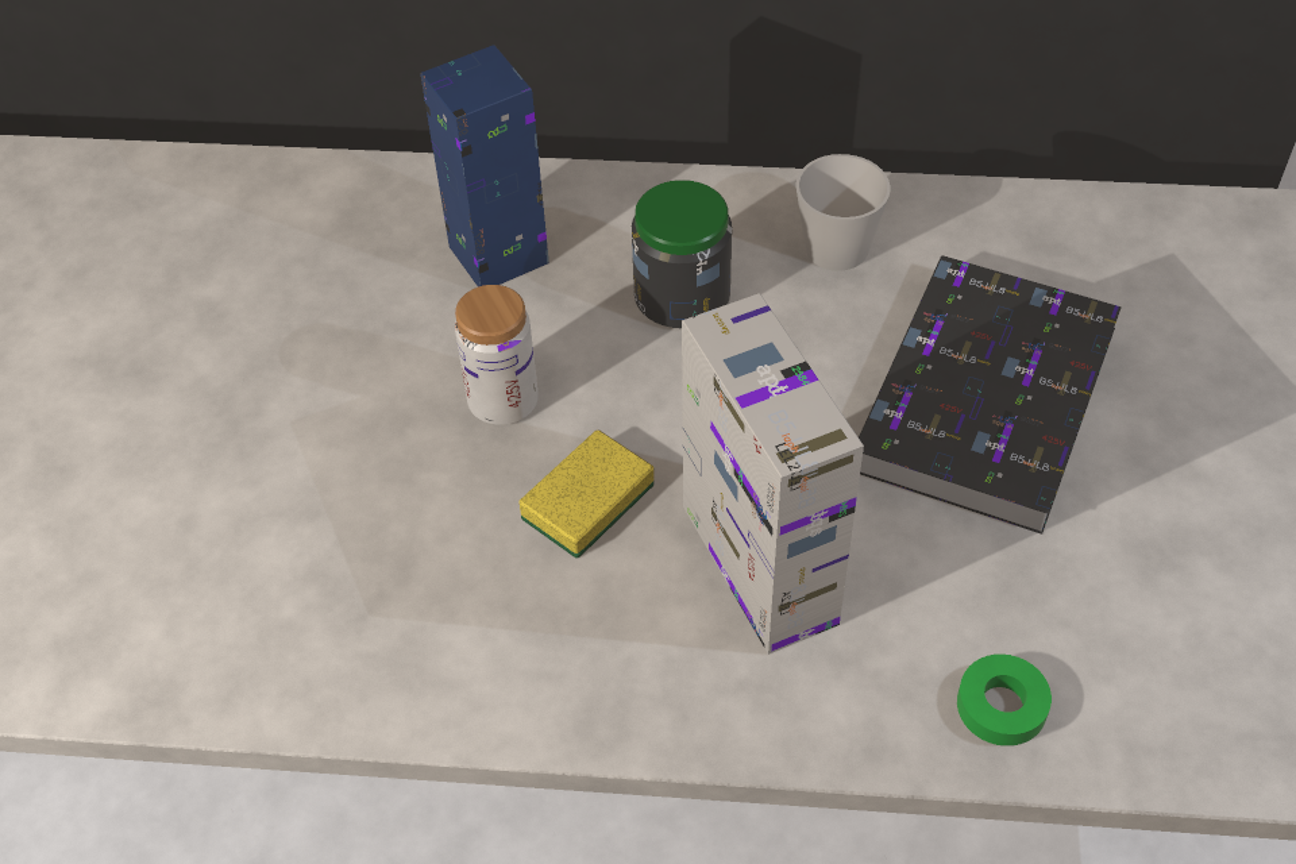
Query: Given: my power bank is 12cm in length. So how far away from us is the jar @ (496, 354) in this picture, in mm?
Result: 1359 millimeters
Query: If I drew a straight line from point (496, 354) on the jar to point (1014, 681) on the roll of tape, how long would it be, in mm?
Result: 492 millimeters
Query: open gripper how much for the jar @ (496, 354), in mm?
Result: 60 millimeters
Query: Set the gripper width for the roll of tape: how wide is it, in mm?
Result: 68 millimeters
